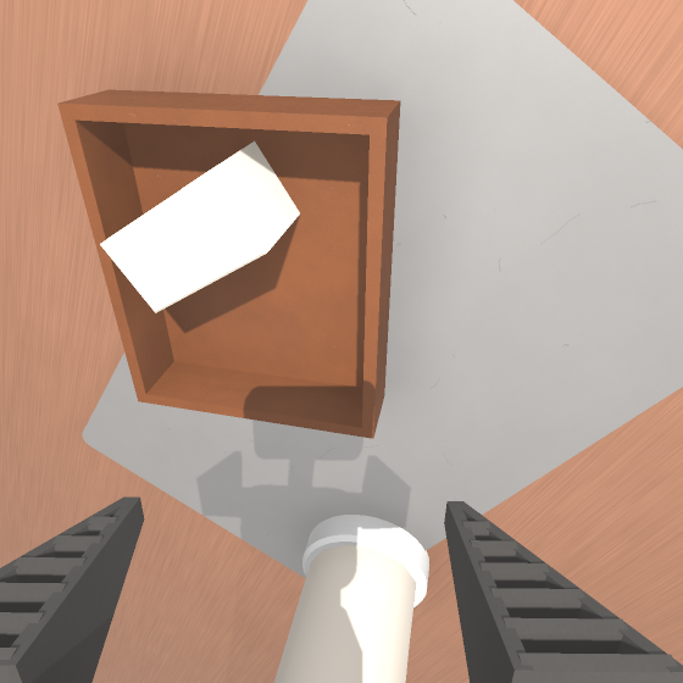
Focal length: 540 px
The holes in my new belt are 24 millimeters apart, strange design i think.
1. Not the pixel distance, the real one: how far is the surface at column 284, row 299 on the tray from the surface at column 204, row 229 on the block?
77 millimeters.
